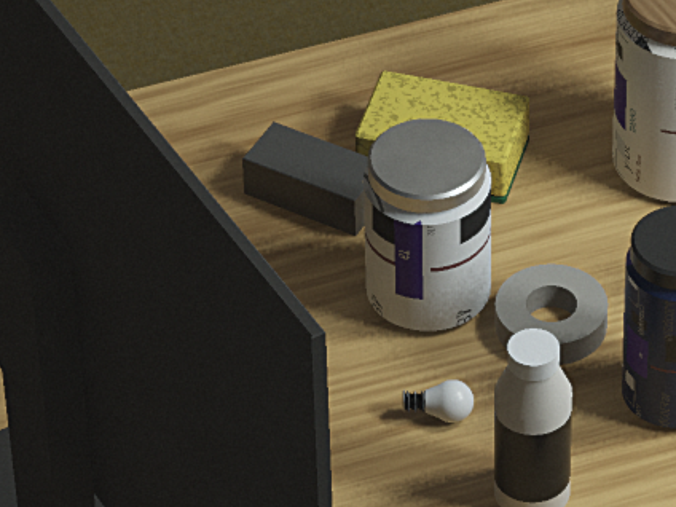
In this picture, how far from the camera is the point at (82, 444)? The range from the camera to the point at (82, 444) is 2.47 m.
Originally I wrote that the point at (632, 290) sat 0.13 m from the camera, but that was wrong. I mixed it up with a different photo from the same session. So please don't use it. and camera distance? Measured from the camera, the point at (632, 290) is 2.57 m away.
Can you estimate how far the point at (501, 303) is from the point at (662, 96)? Measured in 3D, the distance from the point at (662, 96) to the point at (501, 303) is 0.16 m.
